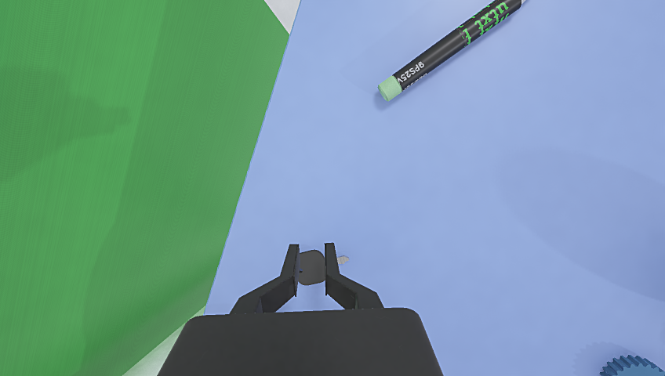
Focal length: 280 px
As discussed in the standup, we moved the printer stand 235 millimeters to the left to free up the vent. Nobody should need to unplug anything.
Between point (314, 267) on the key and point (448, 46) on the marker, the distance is 185 millimeters.
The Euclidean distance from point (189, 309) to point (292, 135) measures 554 millimeters.
